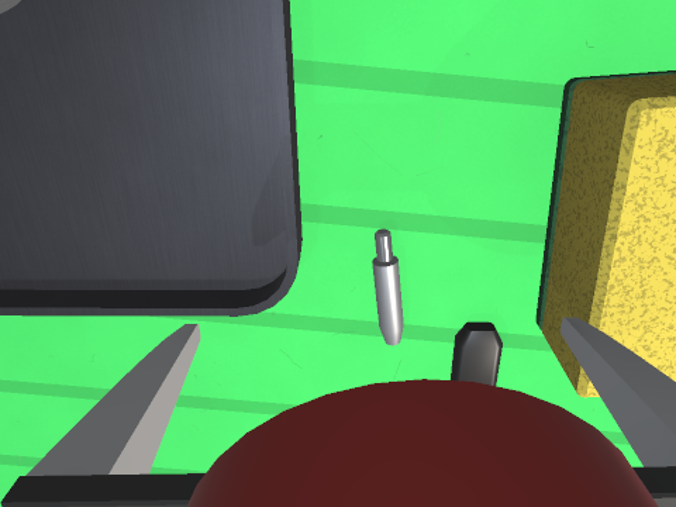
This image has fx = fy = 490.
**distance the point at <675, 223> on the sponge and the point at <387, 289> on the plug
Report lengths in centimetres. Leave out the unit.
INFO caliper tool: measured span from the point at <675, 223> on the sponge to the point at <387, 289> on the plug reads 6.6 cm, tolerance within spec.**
6.6

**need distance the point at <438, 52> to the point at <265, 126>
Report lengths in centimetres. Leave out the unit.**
4.4

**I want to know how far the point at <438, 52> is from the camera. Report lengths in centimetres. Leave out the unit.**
11.2

